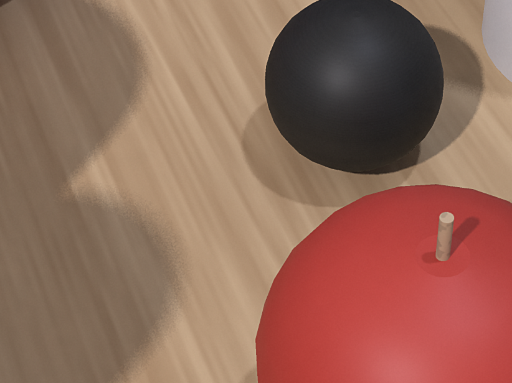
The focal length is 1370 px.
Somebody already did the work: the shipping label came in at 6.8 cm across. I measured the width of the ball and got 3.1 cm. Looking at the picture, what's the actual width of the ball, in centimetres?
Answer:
3.1 centimetres
